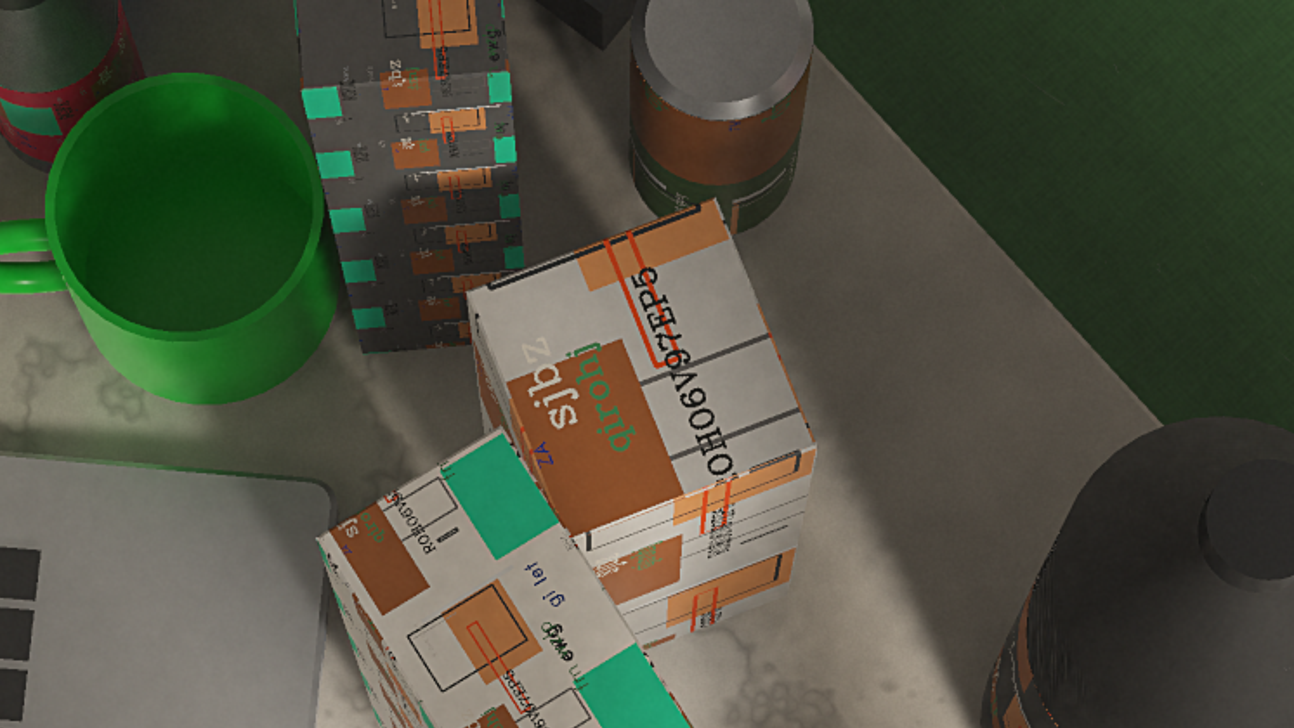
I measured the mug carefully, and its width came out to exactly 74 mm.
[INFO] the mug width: 74 mm
